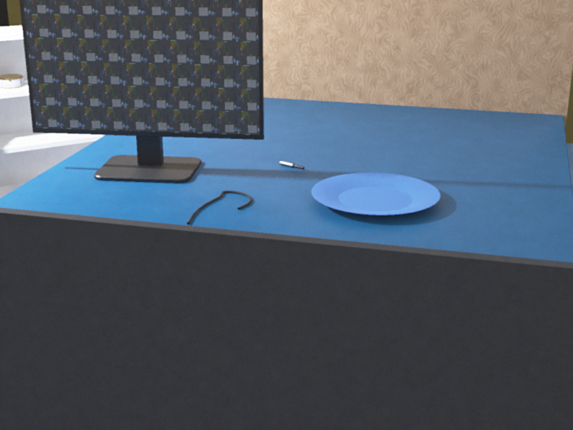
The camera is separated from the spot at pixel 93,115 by 202.1 cm.
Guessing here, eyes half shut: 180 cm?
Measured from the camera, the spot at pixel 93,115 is 202.1 cm away.
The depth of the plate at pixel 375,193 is 189.3 cm.
